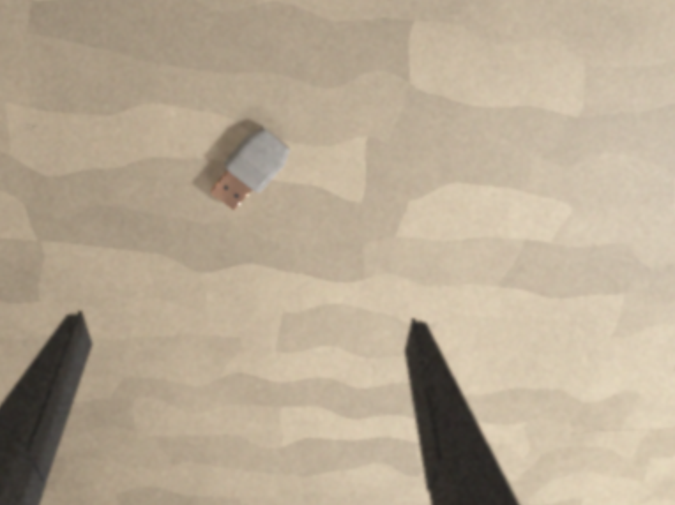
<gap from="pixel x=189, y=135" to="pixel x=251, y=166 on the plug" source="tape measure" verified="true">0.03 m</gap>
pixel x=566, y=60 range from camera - 0.27 m
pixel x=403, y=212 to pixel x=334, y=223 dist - 0.03 m
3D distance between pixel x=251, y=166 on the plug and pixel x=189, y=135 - 0.03 m
